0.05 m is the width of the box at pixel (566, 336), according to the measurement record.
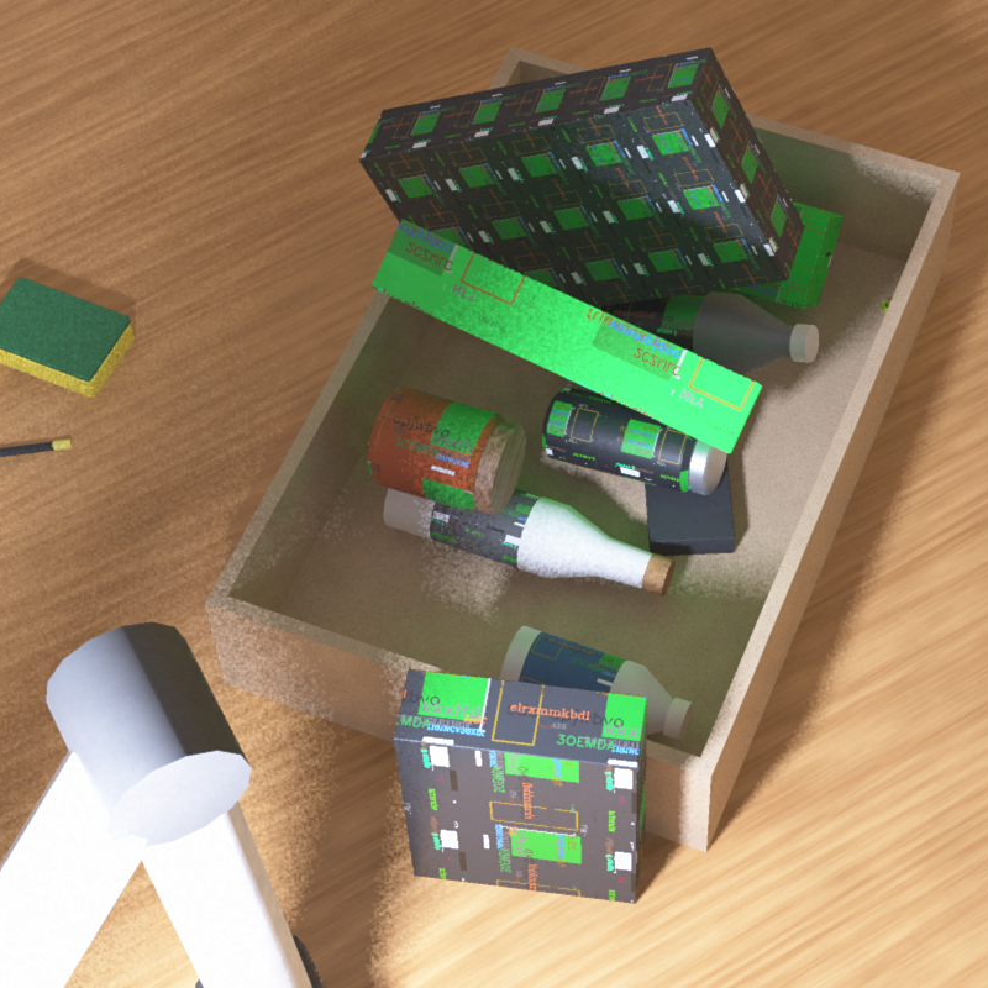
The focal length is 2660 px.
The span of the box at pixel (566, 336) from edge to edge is 0.05 m.
